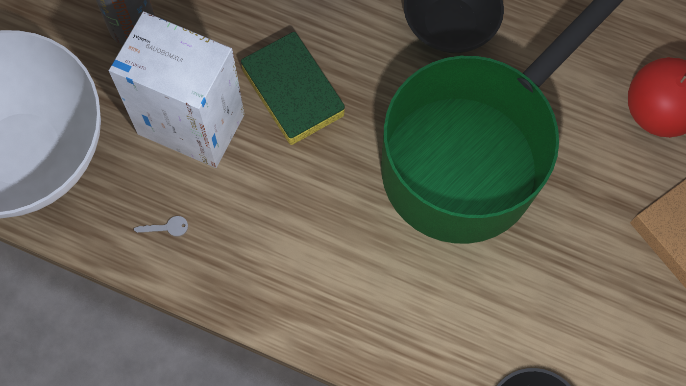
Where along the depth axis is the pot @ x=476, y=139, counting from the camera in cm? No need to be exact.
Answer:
approx. 107 centimetres
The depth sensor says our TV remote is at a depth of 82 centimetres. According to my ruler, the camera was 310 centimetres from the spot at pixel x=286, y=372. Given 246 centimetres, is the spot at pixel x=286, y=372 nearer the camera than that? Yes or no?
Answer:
no
